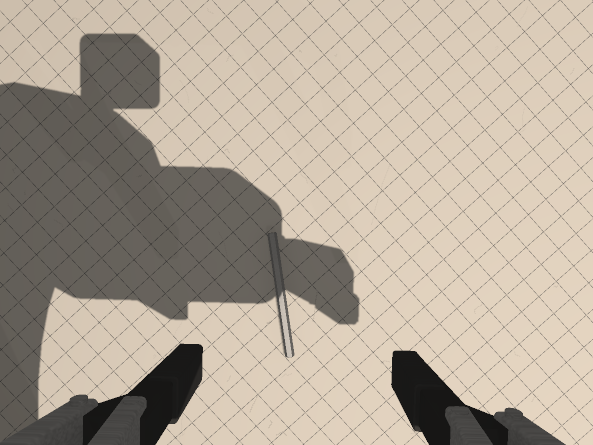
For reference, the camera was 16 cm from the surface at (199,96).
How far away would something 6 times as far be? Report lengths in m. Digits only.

0.96

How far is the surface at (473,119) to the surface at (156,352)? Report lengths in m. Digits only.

0.159

